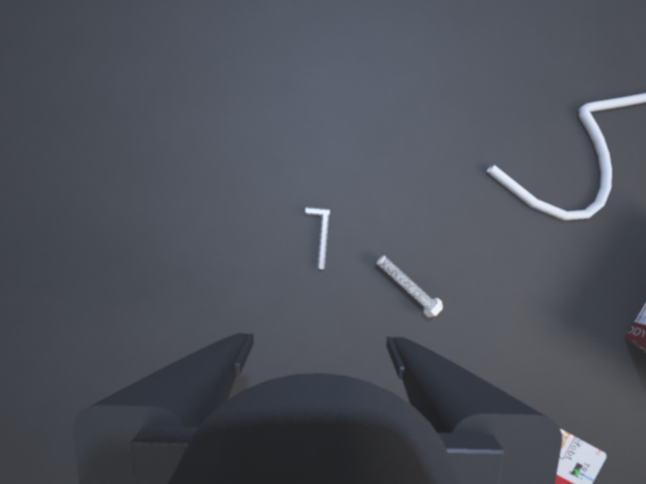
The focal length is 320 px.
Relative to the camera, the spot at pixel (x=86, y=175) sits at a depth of 215mm.
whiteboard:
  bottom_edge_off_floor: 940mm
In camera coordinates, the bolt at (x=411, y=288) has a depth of 223mm.
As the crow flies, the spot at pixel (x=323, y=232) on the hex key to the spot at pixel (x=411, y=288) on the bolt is 73mm.
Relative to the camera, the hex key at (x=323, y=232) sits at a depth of 223mm.
